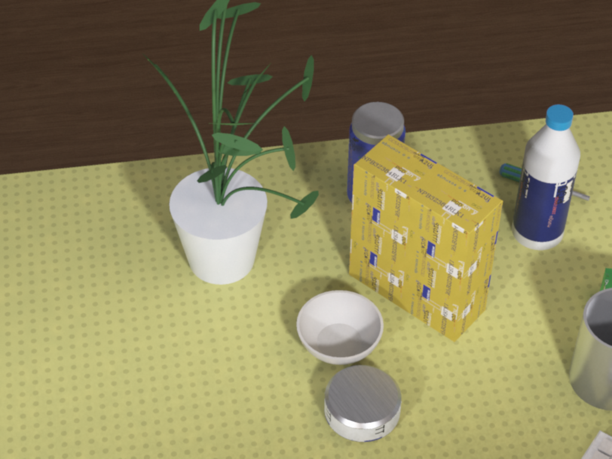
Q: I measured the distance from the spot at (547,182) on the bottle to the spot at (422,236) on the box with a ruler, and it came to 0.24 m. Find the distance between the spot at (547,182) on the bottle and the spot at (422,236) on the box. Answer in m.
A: 0.24
